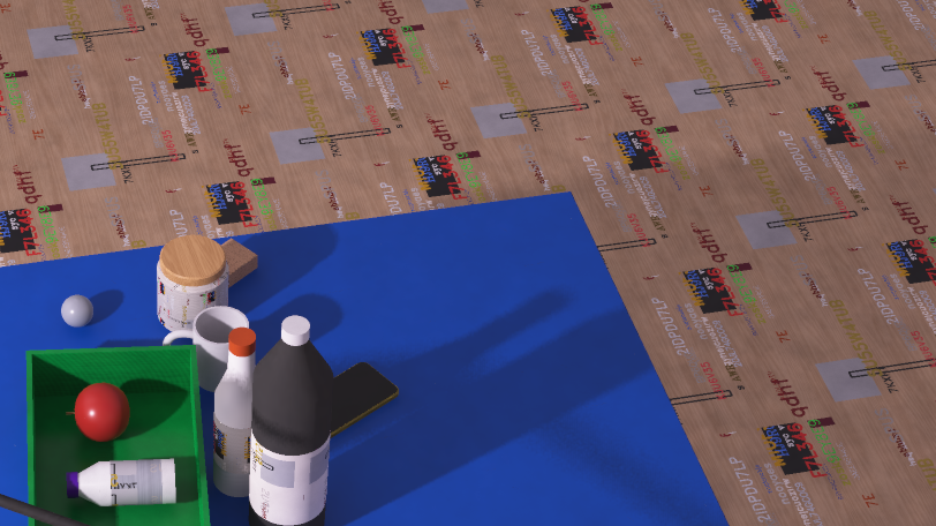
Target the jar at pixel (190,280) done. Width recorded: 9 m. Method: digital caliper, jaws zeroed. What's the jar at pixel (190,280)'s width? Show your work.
9 m can't be right, so I'll go by the picture.
Depth ~ 298.8 cm
Opposite edges: (157, 283), (227, 283)
Span in the image = 227 - 157 = 70 px
Focal length ~ 2460 px
Physical span = depth * span in the image / focal length = 298.8 * 70 / 2460 = 8.5 cm
